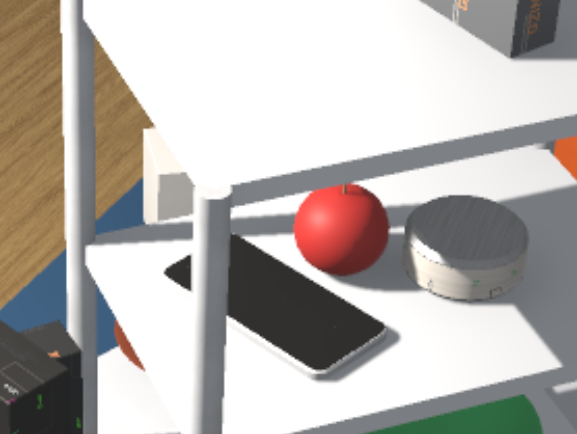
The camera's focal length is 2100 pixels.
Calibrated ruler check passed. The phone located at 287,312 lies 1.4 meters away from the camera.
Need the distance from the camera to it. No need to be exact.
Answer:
1.4 meters
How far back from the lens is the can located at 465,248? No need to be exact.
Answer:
about 1.4 meters
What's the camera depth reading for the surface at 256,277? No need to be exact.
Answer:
about 1.4 meters
